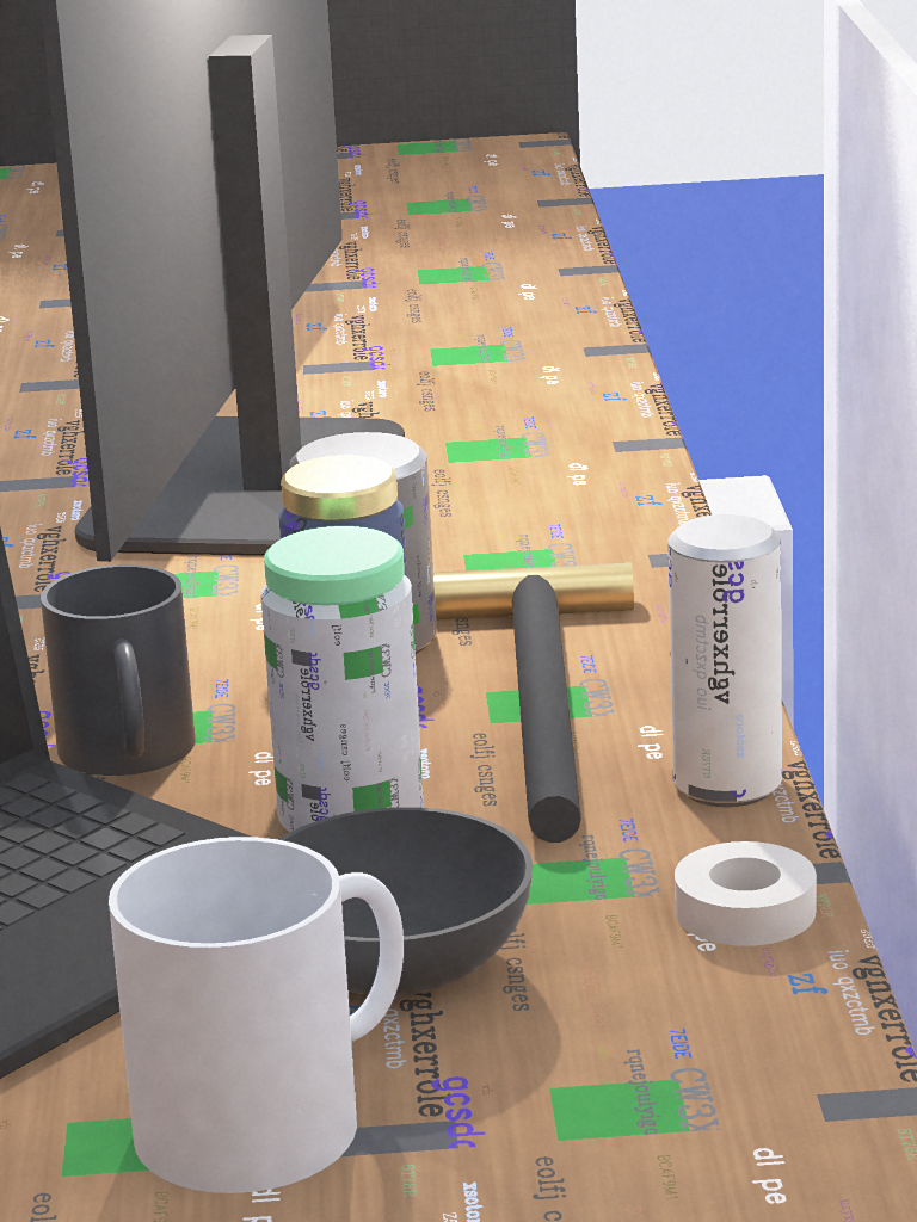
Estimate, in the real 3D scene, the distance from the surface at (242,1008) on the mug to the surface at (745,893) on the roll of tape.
Roughly 28.7 centimeters
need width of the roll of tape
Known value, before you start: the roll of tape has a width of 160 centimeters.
About 6.2 centimeters, going by the photo. Is 160 centimeters a typo?
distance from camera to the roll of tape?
Roughly 134.4 centimeters
